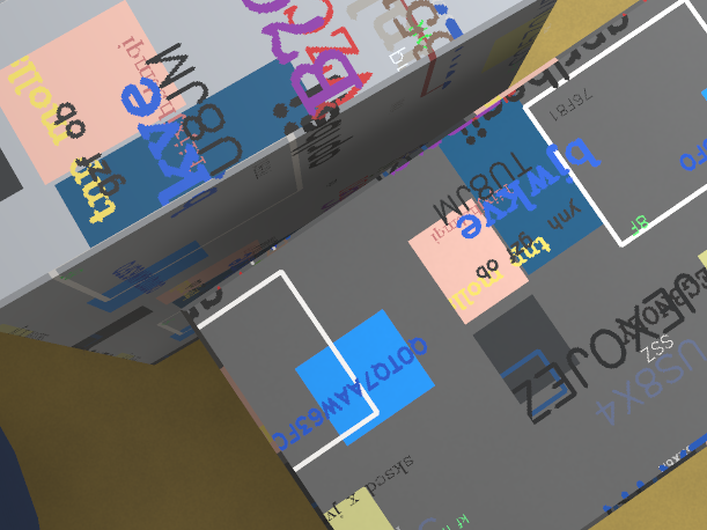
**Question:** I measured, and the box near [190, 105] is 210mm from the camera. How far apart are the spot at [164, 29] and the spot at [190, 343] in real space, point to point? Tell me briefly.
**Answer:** Straight line: 216mm.

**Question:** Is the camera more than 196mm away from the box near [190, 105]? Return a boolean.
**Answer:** True

